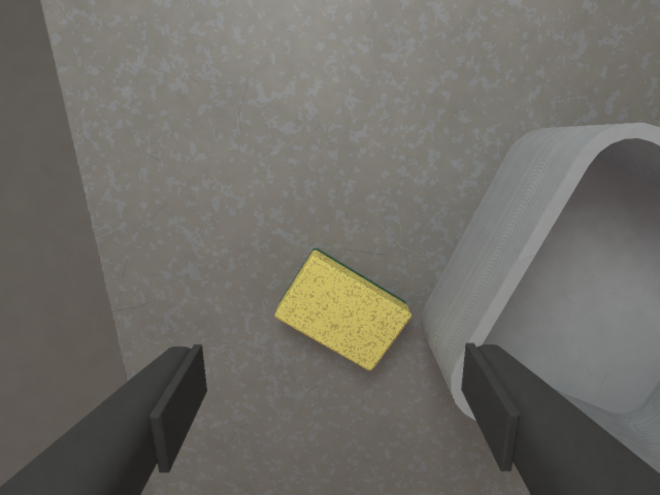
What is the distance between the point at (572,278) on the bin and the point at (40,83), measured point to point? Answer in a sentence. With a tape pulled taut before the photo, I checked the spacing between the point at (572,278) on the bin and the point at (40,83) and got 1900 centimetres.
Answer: It looks closer to 127.5 centimetres, so I'd double-check that 1900 centimetres.
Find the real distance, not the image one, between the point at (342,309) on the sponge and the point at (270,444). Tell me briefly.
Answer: Approximately 15.5 centimetres.
